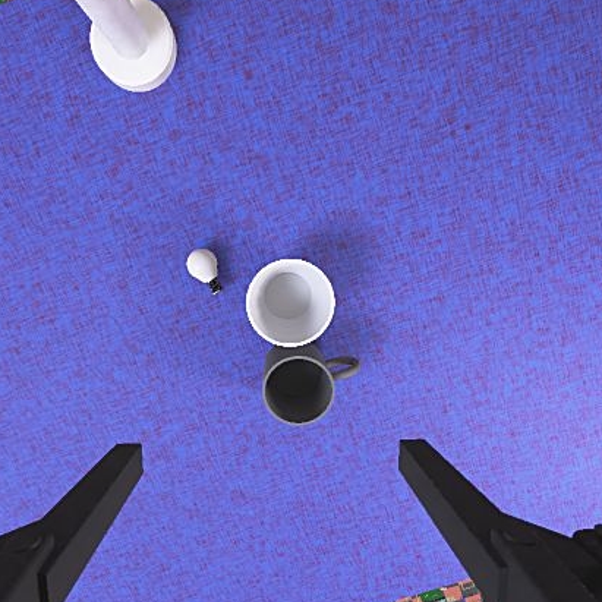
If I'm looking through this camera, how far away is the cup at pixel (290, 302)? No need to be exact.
0.48 m.
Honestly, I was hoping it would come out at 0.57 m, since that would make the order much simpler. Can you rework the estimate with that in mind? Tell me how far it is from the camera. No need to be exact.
0.48 m.
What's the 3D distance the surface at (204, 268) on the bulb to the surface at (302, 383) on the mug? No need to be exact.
0.19 m.
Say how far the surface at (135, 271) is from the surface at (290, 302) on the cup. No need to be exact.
0.2 m.
